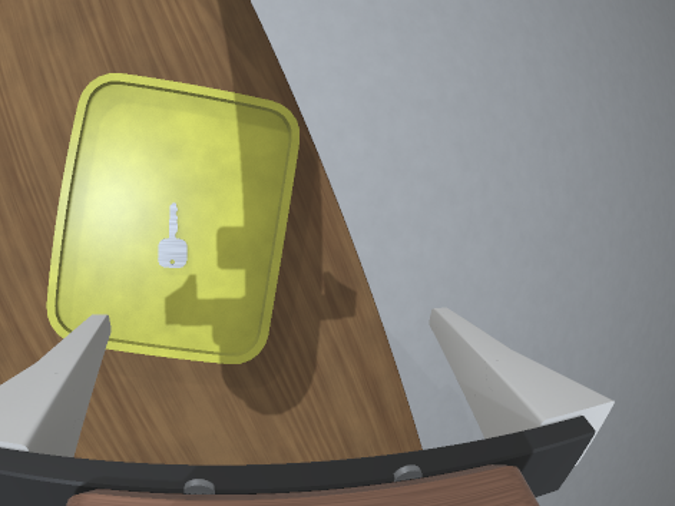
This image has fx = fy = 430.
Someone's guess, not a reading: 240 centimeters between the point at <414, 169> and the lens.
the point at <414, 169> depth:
129.8 centimeters
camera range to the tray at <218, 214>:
35 centimeters
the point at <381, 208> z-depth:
126.2 centimeters
